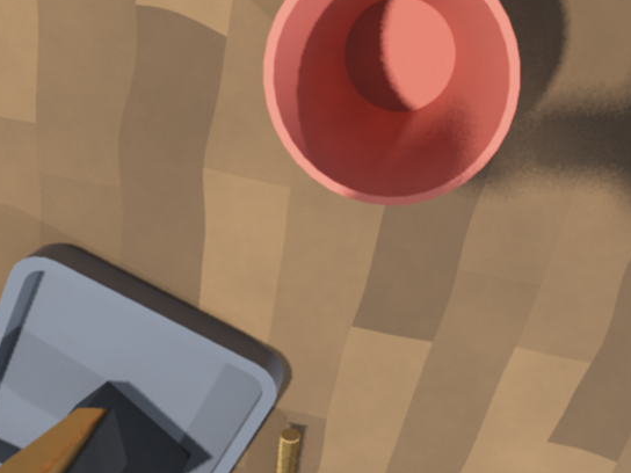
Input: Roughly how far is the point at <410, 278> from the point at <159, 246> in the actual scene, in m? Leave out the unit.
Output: 0.134
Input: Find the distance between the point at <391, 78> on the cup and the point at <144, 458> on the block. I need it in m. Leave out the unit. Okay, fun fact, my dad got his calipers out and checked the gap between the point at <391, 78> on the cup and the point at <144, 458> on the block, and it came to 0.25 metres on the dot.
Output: 0.25
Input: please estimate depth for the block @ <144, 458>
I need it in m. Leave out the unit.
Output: 0.344
